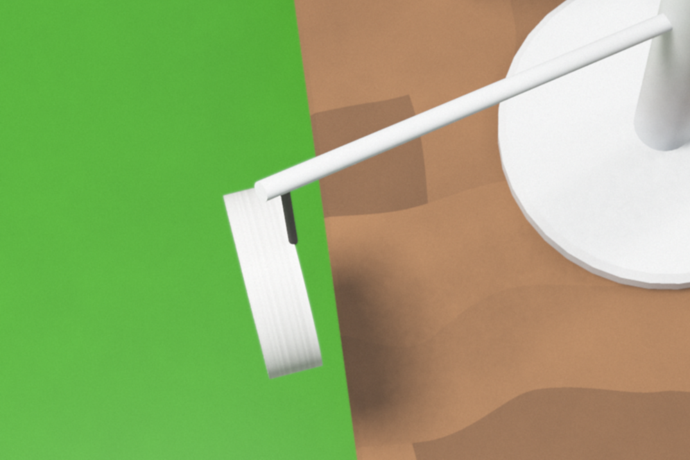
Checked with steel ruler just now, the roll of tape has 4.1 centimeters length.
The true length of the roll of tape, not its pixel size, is 4.1 centimeters.
